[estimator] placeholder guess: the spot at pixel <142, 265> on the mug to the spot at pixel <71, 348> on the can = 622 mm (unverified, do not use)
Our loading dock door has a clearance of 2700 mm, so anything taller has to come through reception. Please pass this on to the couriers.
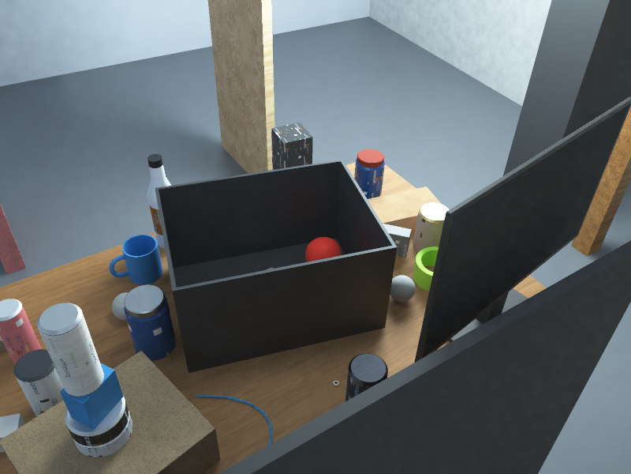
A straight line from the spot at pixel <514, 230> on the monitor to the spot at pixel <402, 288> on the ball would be 297 mm long.
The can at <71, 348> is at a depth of 722 mm.
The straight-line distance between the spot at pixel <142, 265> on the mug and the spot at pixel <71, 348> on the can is 522 mm.
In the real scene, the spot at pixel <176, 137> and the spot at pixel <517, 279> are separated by 2318 mm, point to point.
